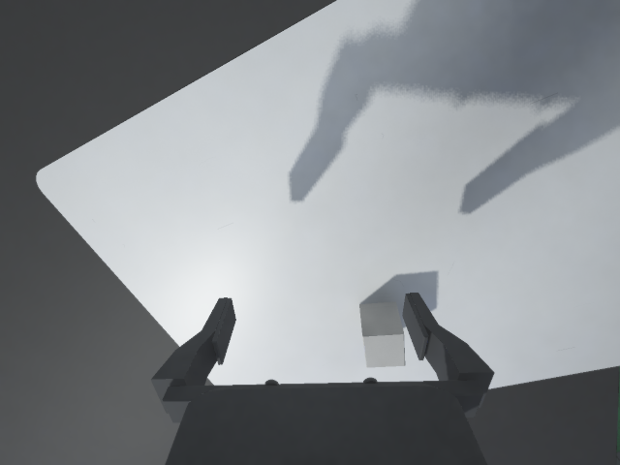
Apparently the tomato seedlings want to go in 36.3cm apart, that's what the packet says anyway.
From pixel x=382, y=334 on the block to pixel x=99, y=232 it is 19.7cm.
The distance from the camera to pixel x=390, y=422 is 8.5cm.
